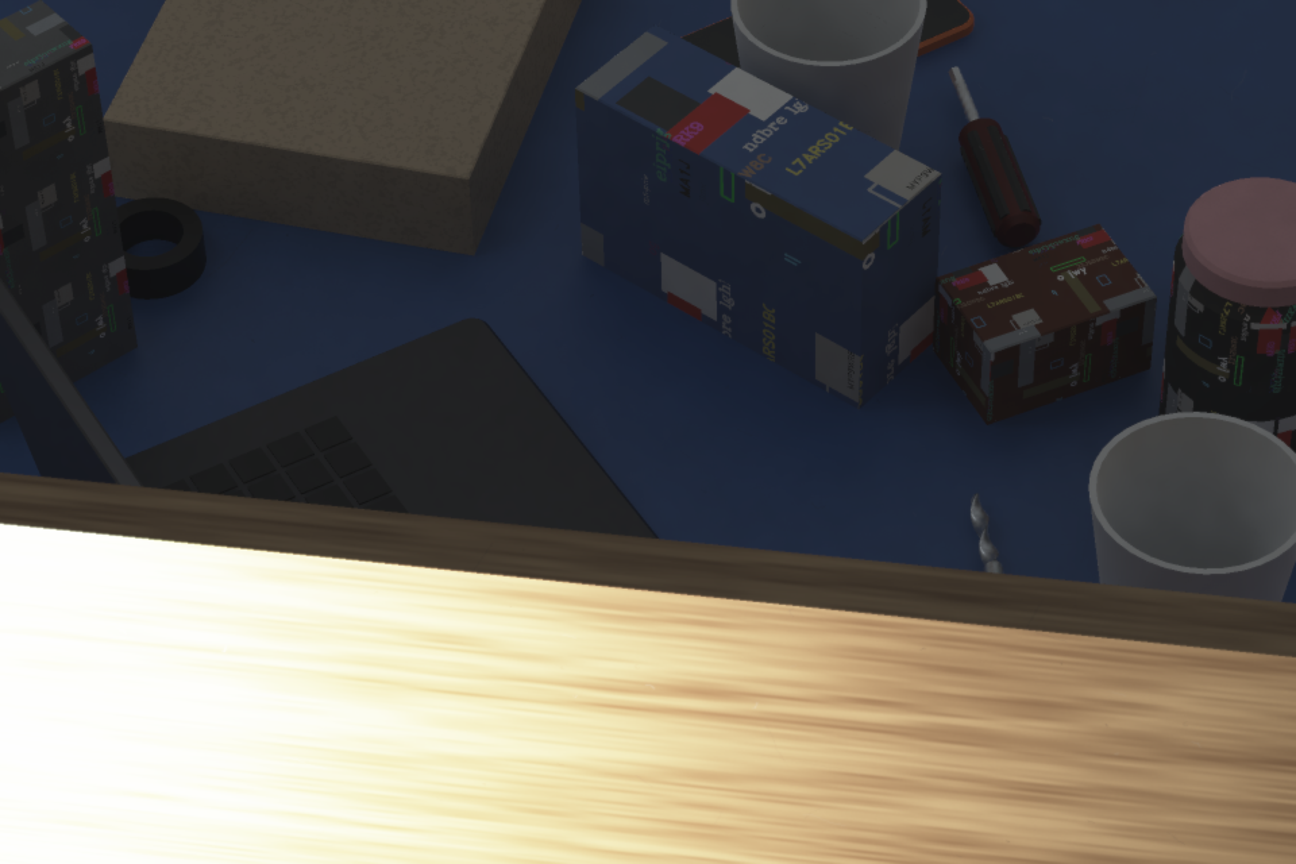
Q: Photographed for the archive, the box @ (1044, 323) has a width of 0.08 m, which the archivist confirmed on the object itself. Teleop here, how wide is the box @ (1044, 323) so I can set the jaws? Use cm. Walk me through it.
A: Actual size = 8.0 cm (from the question)
Answer: 8.0 cm
